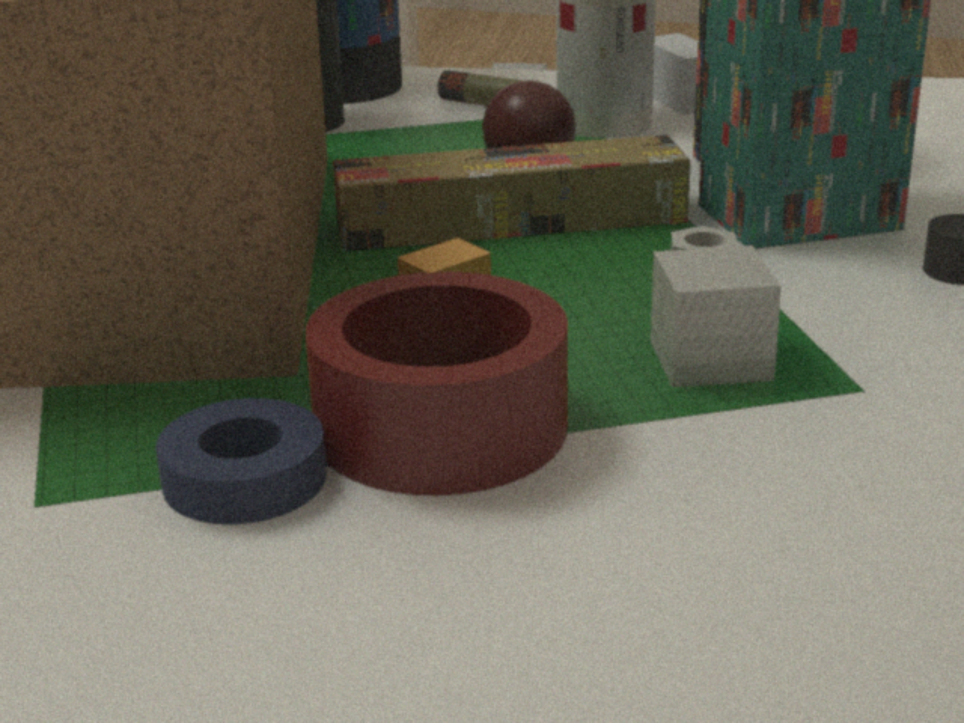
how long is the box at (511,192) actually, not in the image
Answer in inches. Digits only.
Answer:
7.6
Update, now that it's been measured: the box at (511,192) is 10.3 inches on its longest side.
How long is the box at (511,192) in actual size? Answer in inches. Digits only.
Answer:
10.3
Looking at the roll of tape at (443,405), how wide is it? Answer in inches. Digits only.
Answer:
5.4
